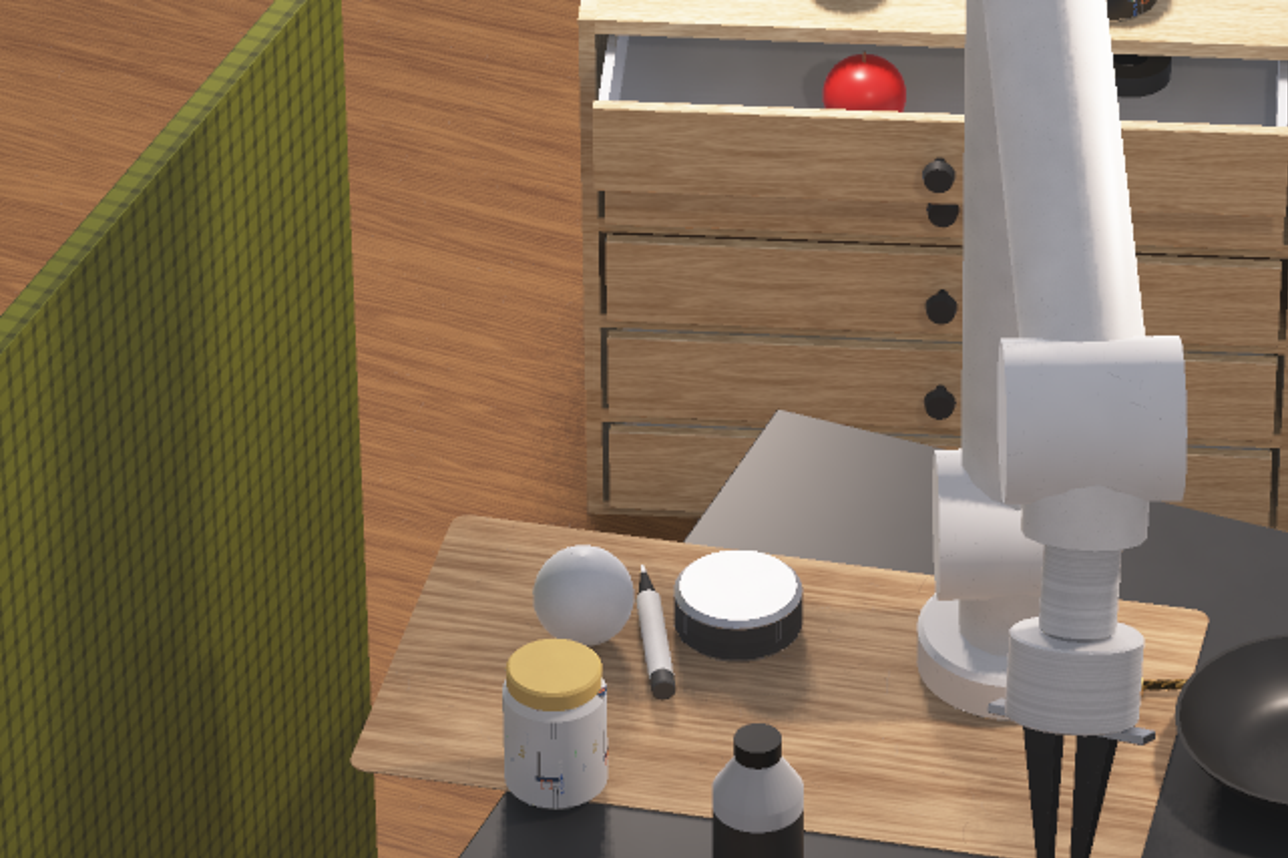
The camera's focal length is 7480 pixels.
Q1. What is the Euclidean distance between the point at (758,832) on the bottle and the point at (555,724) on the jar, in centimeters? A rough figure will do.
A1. My estimate is 17 centimetres.

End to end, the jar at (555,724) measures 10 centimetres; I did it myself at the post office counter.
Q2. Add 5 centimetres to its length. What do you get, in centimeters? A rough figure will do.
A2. That would be 15 centimetres.

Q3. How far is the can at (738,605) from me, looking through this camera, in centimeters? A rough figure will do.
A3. 453 centimetres.

